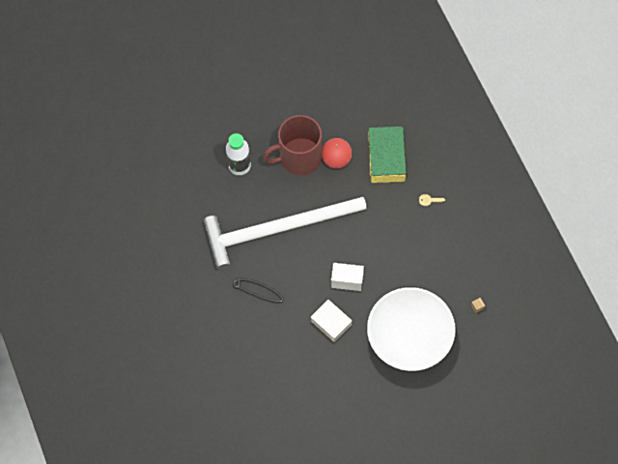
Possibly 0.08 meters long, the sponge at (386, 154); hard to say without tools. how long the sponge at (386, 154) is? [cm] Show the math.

Distance ≈ 295.8 cm
Edges: (385, 127), (388, 181)
Apparent size = sqrt((388 - 385)^2 + (181 - 127)^2) = 54 px
Focal length ≈ 1420 px
True size = distance * apparent size / focal length = 295.8 * 54 / 1420 = 11.2 cm
